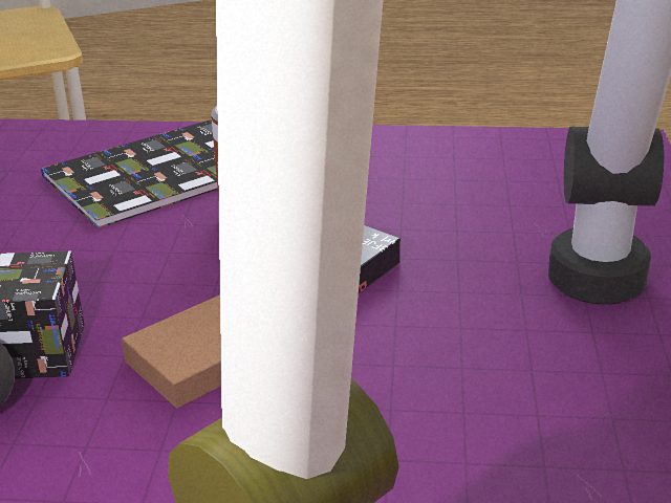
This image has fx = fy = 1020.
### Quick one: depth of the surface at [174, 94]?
3245 millimetres

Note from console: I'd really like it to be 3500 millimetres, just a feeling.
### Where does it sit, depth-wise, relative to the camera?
3245 millimetres

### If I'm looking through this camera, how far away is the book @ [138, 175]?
1094 millimetres

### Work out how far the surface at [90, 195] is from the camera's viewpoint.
1057 millimetres

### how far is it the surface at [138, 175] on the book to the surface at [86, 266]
171 millimetres

